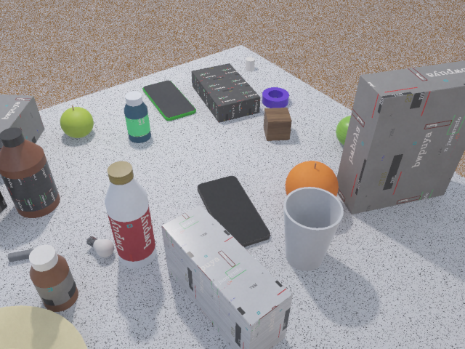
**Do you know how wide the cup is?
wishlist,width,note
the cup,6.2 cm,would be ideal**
The width of the cup is 6.8 cm.

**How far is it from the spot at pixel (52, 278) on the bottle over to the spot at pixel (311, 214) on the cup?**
As the crow flies, the spot at pixel (52, 278) on the bottle to the spot at pixel (311, 214) on the cup is 34.9 cm.

